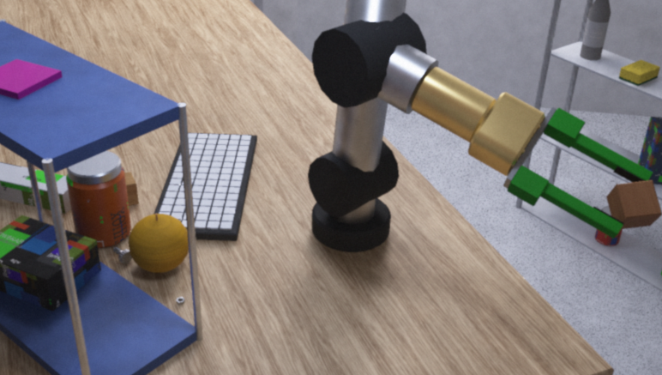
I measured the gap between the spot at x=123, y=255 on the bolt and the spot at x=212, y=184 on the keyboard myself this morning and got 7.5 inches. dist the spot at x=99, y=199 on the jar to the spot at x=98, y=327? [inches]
6.8 inches
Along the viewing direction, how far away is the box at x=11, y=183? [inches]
42 inches
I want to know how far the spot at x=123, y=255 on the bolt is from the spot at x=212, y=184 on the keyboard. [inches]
7.5 inches
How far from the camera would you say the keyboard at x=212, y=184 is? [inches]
43.7 inches
